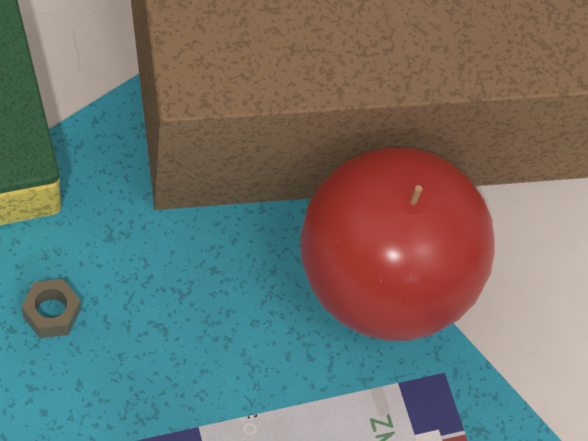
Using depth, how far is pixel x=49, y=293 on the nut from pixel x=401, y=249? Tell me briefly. 5.5 in or so.
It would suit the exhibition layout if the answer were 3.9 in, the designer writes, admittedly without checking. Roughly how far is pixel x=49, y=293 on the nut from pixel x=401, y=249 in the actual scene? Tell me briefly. I'd say 5.5 in.
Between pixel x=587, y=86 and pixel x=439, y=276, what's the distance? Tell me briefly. roughly 3.9 in
